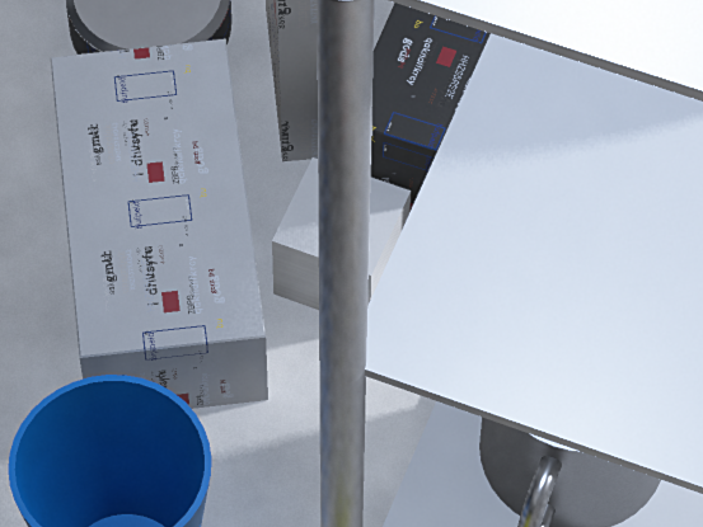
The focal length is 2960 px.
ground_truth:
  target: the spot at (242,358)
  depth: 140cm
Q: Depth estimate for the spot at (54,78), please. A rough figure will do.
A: 146cm
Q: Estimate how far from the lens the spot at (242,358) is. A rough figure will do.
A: 140cm
